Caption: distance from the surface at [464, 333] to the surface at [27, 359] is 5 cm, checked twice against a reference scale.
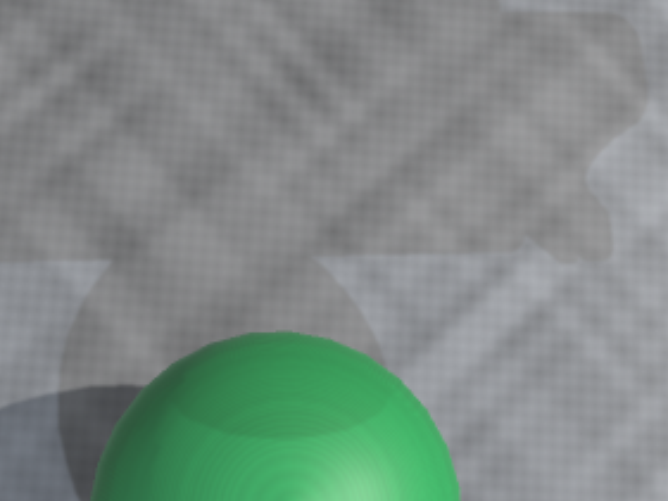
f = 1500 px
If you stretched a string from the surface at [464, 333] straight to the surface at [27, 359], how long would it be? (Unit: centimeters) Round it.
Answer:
5 cm
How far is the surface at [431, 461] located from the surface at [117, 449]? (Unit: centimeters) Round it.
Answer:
3 cm
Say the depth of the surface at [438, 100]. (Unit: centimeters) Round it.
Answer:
18 cm
